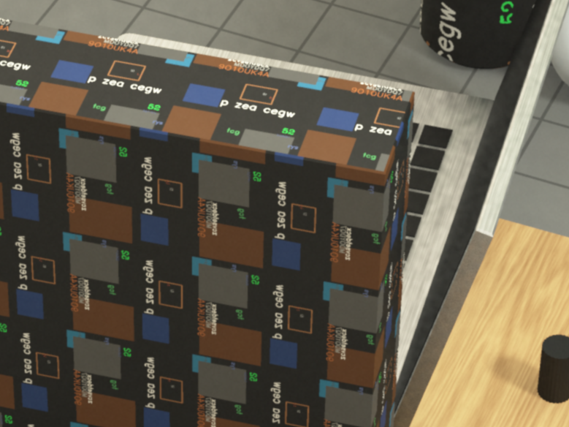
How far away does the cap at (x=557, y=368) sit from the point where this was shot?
Roughly 144.2cm.
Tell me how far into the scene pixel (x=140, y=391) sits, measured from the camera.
Roughly 125.7cm.
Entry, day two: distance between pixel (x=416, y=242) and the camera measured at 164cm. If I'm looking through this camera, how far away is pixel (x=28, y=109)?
Roughly 125.3cm.
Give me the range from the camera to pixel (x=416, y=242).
164cm.
